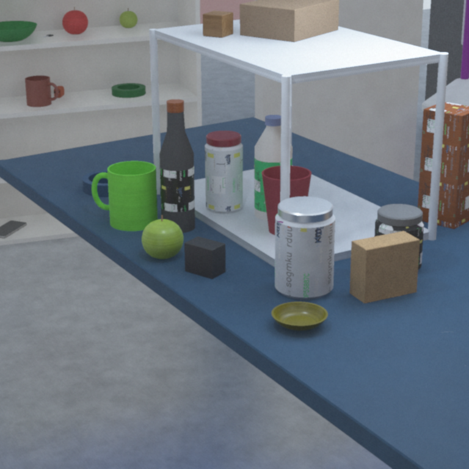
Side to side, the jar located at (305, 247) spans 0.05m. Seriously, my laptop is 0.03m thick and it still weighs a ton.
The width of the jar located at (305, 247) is 0.05m.
